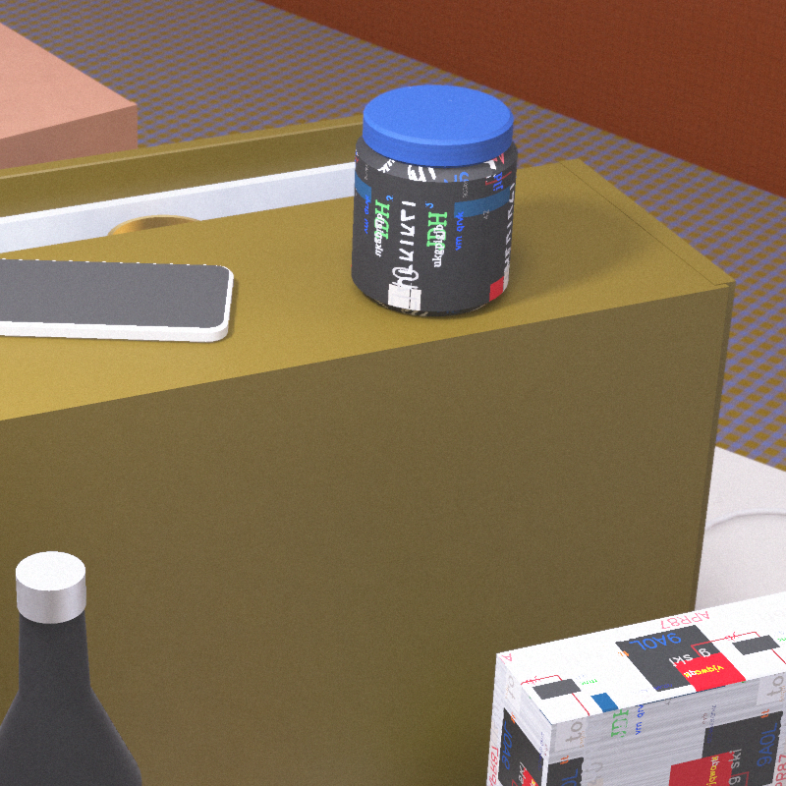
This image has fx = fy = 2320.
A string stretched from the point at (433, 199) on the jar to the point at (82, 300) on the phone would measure 18.3 centimetres.
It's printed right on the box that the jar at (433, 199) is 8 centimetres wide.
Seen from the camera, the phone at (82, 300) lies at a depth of 118.9 centimetres.
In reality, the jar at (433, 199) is 8 centimetres wide.
